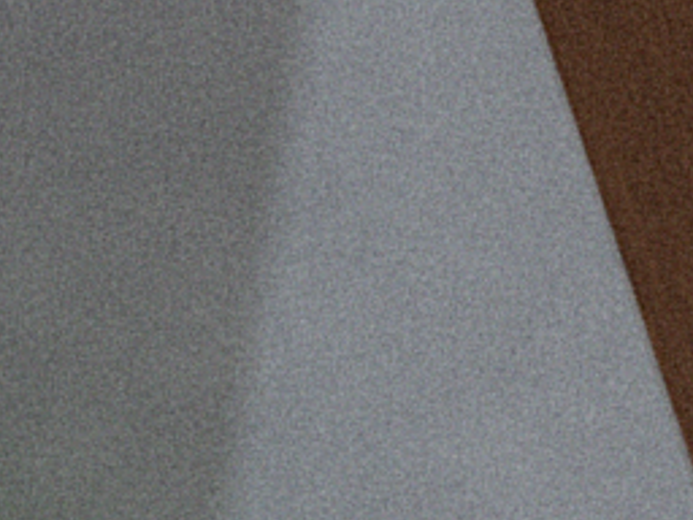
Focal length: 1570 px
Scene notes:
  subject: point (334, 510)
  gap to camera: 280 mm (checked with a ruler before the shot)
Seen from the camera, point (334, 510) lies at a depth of 280 mm.
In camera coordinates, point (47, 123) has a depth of 292 mm.
